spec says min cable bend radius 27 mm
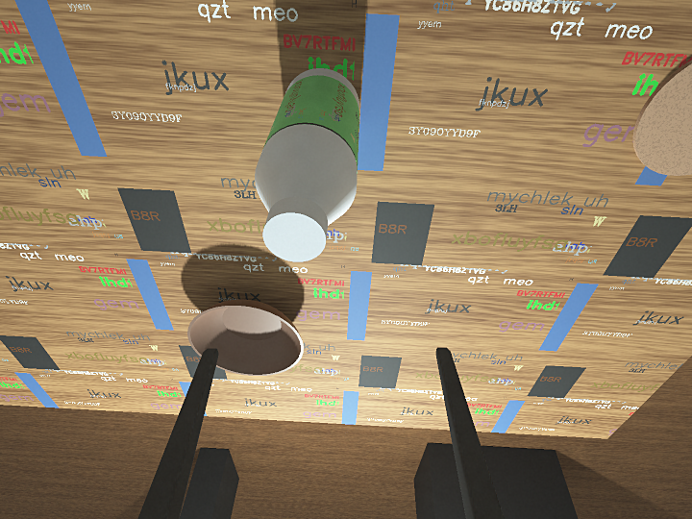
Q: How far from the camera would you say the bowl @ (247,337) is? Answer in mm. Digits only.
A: 501
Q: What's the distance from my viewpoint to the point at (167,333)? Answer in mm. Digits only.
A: 509
